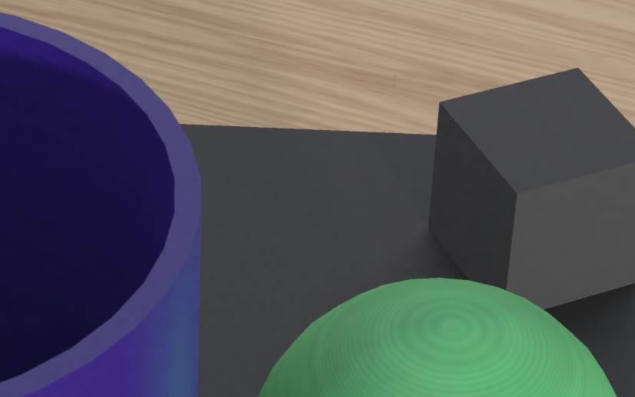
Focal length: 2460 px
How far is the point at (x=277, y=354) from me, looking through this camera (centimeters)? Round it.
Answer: approx. 42 cm
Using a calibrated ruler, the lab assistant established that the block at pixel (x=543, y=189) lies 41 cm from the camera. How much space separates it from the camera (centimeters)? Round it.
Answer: 41 cm
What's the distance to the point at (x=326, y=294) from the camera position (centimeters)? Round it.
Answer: approx. 43 cm
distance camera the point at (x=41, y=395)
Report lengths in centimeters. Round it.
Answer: approx. 25 cm
